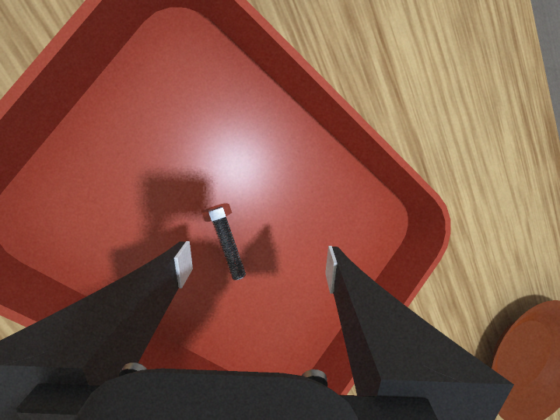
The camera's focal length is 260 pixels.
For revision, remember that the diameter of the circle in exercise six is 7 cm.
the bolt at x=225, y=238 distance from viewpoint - 20 cm
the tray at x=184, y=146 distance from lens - 19.8 cm
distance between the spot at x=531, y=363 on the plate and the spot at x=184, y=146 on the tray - 47.7 cm
